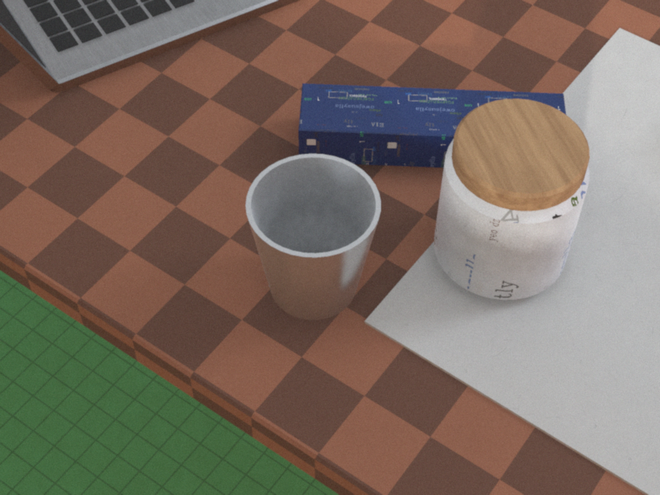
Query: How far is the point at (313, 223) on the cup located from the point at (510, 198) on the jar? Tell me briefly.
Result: ~137 mm
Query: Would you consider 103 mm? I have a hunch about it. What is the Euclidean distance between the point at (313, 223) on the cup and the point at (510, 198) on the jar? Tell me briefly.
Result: I'd say 137 mm.
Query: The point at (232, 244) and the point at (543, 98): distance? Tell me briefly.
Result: 233 mm
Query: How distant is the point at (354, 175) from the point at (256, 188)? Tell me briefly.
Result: Just about 59 mm.
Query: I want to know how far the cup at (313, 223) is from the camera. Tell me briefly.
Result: I'd estimate 702 mm.
